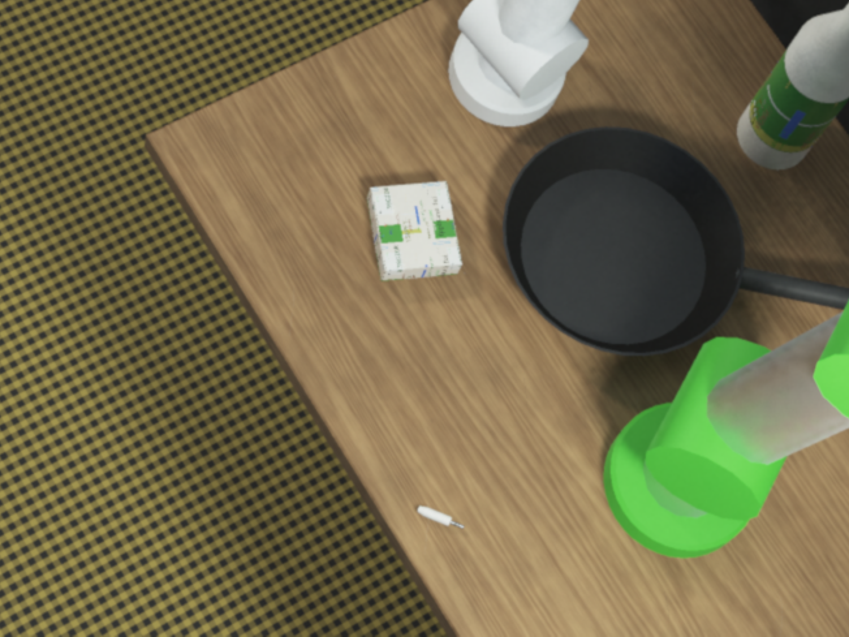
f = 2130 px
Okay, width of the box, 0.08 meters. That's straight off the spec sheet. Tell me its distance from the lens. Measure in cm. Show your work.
Real span = 8.0 cm (from the question)
Edge pixels: (374, 237), (454, 224)
Apparent span = √((454 − 374)² + (237 − 224)²) = 81 px
Depth = focal length × real span / apparent span = 2130 × 8.0 / 81 = 210.4 cm
